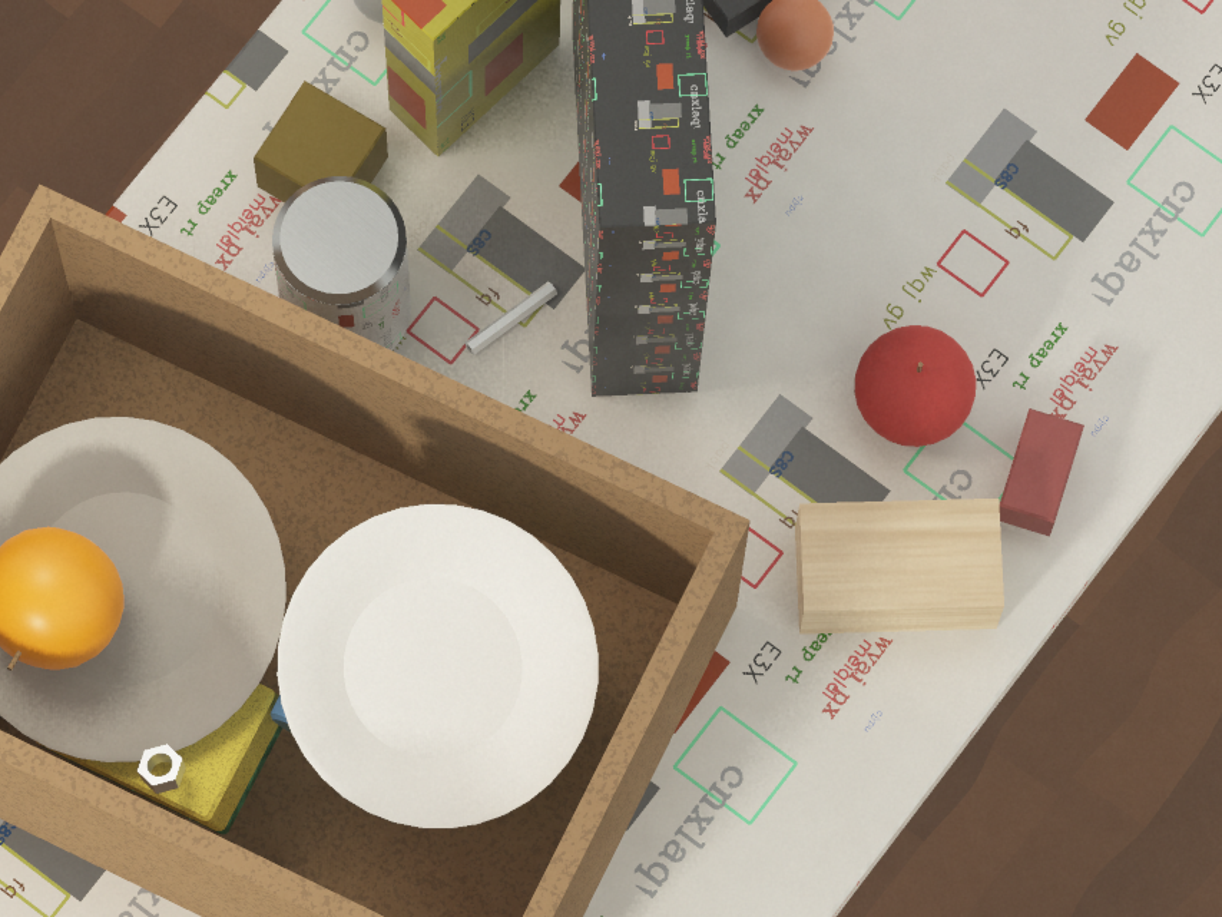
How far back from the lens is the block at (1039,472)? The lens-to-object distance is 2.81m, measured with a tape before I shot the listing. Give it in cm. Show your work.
Distance from the camera ≈ 281.0 cm, as given
So the depth is 281.0 cm.
